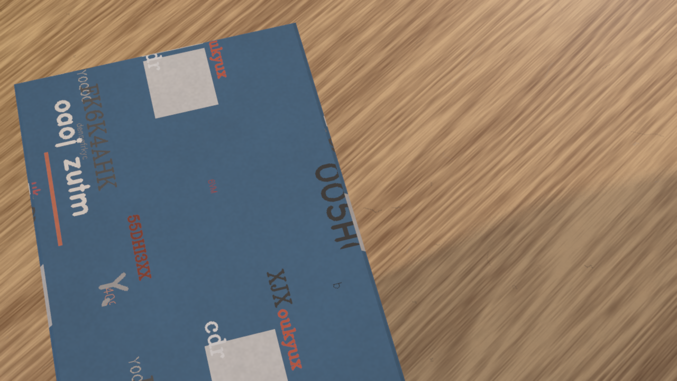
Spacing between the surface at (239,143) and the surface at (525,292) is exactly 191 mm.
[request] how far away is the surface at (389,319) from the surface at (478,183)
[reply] about 62 mm
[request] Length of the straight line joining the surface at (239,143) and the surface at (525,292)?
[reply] 191 mm
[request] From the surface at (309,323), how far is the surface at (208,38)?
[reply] about 265 mm
